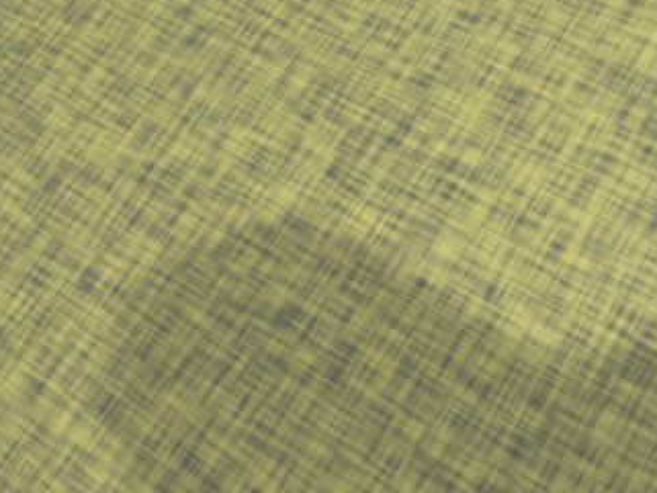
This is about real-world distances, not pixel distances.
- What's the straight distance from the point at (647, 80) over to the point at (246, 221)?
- 5.1 inches
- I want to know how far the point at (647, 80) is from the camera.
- 12.2 inches
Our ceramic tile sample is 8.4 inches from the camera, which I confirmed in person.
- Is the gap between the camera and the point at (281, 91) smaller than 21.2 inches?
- yes
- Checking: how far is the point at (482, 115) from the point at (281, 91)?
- 2.7 inches
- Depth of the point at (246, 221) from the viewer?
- 13.4 inches
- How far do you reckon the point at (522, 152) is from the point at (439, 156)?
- 1 inch
